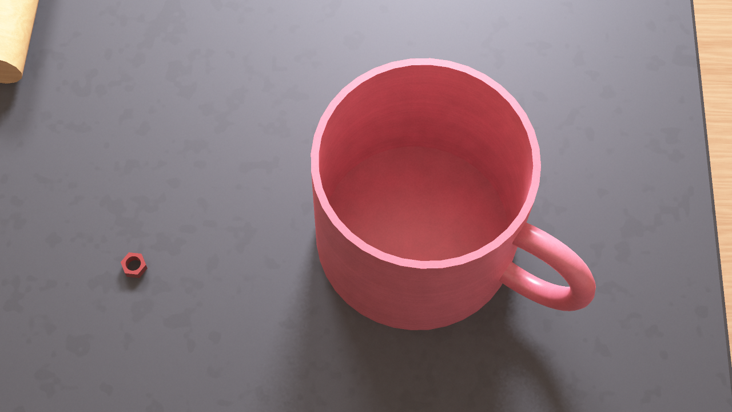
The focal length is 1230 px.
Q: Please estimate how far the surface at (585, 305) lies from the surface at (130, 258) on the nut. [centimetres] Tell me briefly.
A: approx 19.7 cm
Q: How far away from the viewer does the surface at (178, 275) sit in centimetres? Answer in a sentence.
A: That's 53.8 cm.
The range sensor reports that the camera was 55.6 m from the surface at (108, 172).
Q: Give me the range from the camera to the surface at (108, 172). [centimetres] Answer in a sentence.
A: Roughly 55.6 cm. The 55.6 m figure must have the wrong number or unit.
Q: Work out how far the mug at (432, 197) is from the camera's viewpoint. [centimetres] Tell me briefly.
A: Maybe 54.9 cm.
